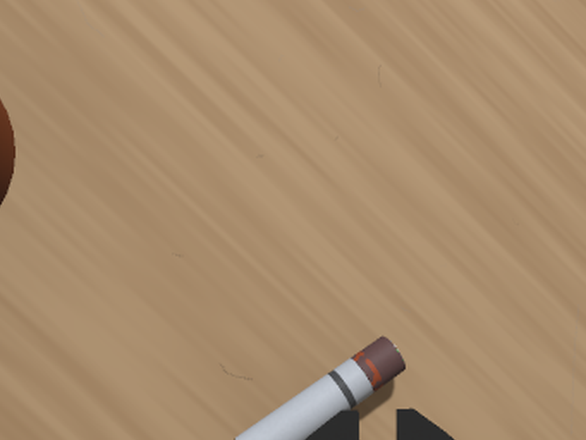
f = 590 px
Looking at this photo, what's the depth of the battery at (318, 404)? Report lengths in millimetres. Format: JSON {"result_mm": 138}
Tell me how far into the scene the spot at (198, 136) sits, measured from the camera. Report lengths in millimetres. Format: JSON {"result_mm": 161}
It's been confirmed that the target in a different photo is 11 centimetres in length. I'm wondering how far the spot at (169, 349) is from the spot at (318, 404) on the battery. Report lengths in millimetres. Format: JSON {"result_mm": 39}
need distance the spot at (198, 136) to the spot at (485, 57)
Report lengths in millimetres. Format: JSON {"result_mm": 89}
